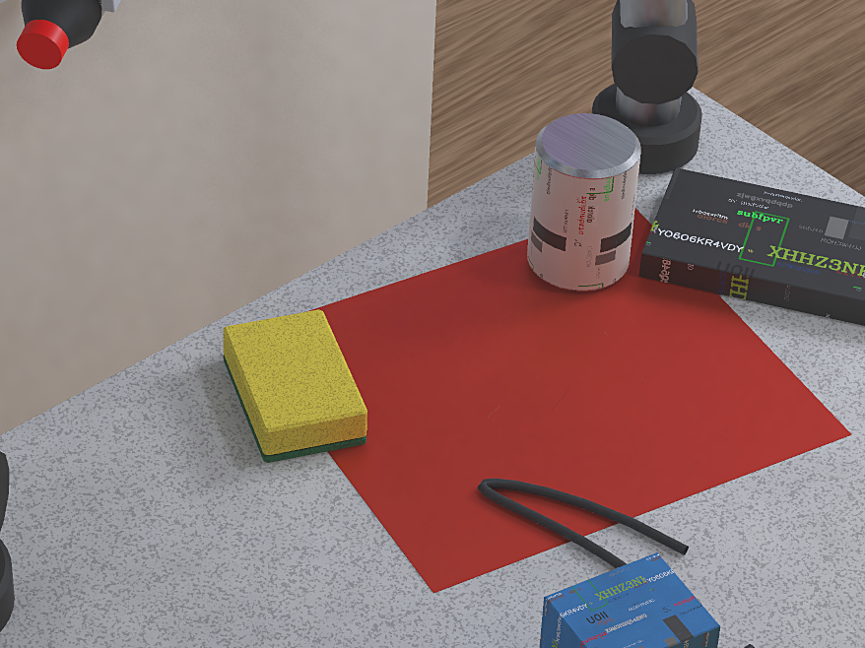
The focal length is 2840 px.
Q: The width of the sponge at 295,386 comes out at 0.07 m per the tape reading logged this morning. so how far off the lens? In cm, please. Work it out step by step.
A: True size ≈ 7.0 cm (your figure)
Edge pixels: (241, 406), (346, 365)
Size in pixels = sqrt((346 - 241)^2 + (406 - 365)^2) = 113 px
Distance = focal length * true size / size in pixels = 2840 * 7.0 / 113 = 175.9 cm
